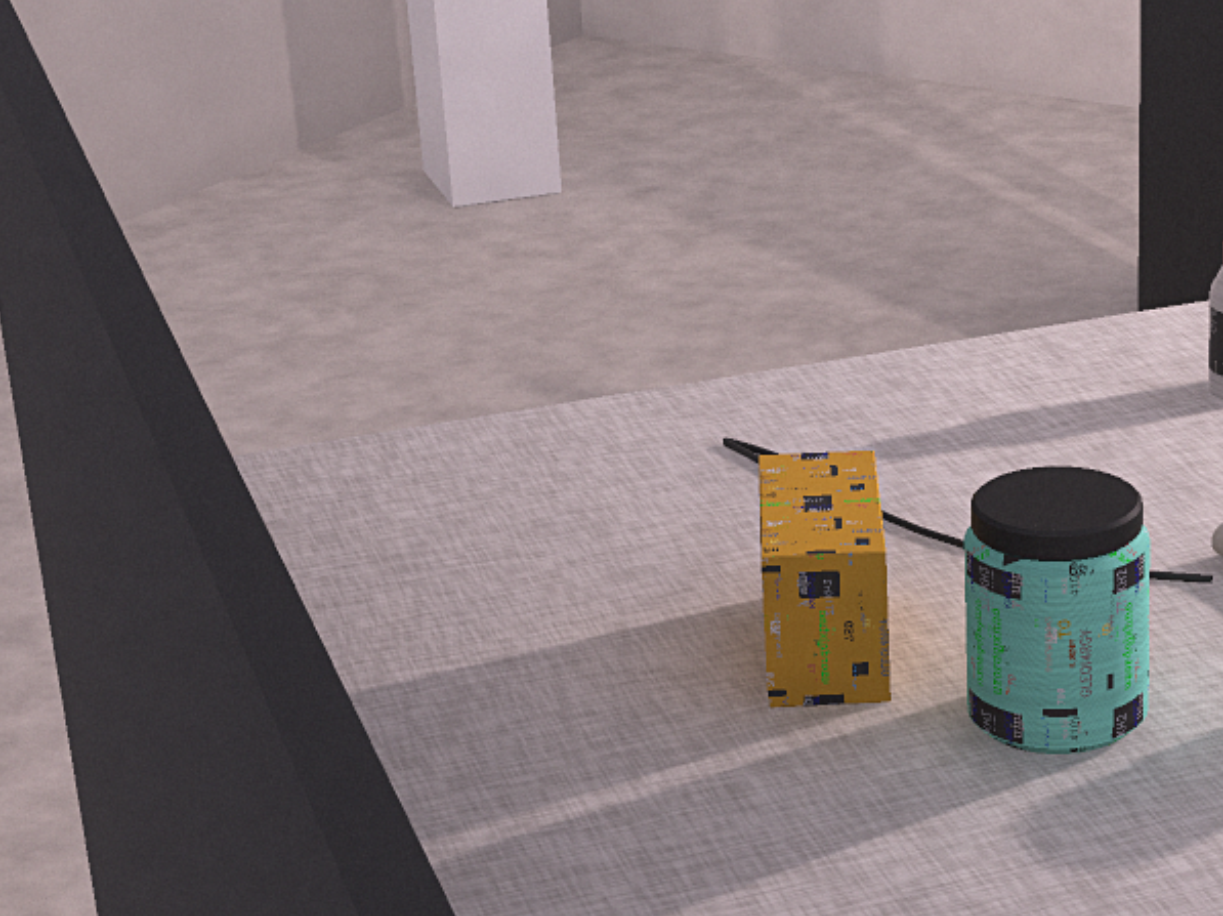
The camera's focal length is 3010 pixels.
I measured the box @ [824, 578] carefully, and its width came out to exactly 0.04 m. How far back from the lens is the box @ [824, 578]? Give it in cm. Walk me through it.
True span = 4.0 cm (from the question)
Endpoints: (763, 581), (886, 576)
Span in the image = √((886 - 763)² + (581 - 576)²) = 123 px
Depth = focal length · true span / span in the image = 3010 · 4.0 / 123 = 97.9 cm
